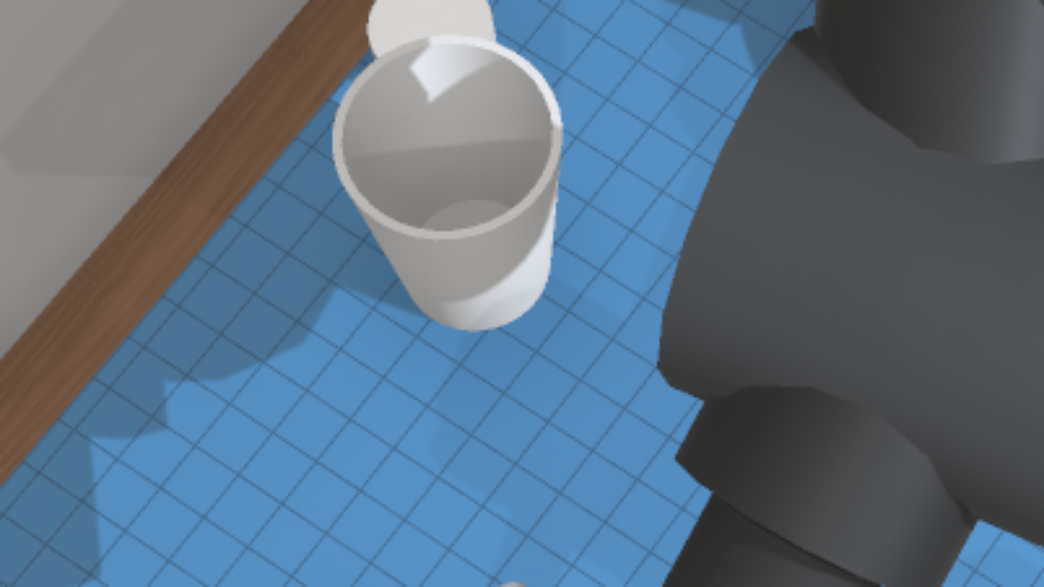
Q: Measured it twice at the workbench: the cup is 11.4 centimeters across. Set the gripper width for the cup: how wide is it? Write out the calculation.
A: Actual size = 11.4 cm (given)
So the width is 11.4 cm.
